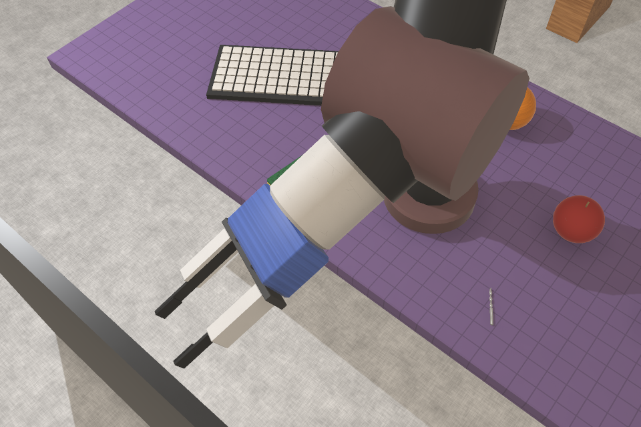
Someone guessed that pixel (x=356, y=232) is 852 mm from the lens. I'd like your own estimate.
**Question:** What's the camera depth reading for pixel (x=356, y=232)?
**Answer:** roughly 947 mm

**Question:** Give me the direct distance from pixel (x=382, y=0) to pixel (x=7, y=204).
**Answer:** roughly 1539 mm

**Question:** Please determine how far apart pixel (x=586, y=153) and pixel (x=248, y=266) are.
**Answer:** roughly 737 mm

